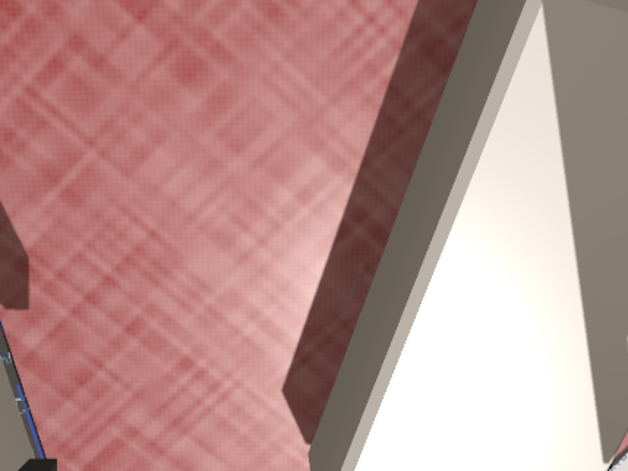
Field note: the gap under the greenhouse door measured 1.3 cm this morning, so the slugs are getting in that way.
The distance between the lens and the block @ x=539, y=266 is 12.1 cm.
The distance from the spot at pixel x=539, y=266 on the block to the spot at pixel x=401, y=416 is 2.9 cm.
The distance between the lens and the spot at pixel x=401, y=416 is 12.9 cm.
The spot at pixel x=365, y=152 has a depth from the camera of 13.4 cm.
